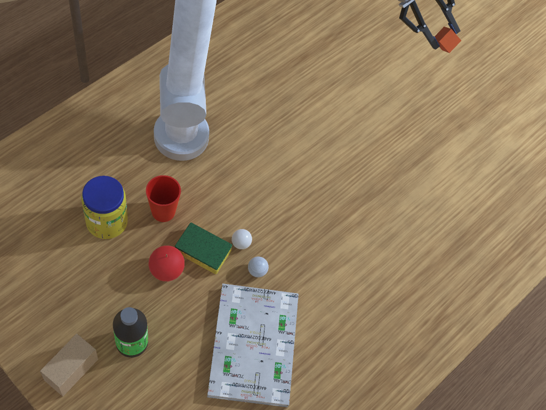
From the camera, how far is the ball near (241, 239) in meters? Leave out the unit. 1.7
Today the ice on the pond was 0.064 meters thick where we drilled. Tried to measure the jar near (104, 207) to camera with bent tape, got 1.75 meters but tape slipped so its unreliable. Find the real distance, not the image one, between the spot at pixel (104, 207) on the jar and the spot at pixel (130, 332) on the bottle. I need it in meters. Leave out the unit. 0.26
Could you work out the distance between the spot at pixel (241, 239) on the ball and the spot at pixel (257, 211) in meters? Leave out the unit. 0.1
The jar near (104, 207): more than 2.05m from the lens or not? No
